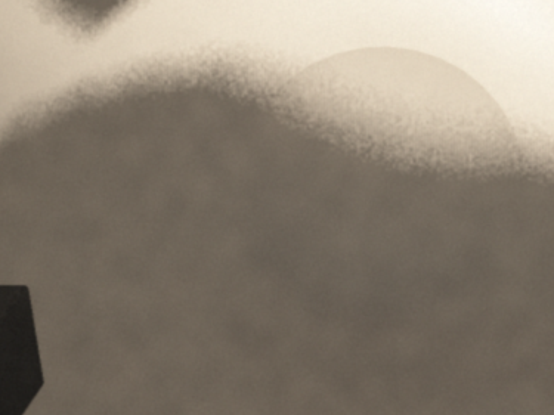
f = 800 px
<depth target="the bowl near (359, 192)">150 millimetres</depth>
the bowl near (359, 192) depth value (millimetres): 150
